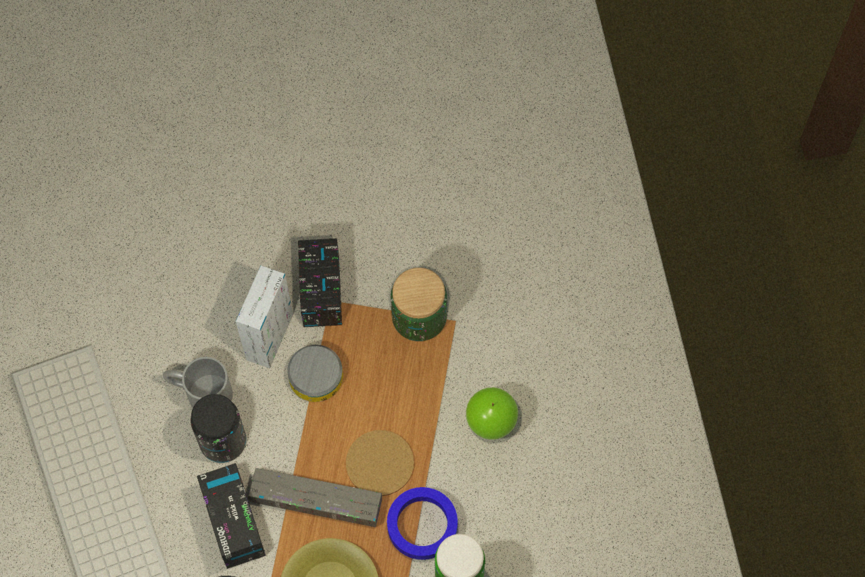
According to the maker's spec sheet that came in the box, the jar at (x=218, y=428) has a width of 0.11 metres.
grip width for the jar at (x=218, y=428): 0.11 metres
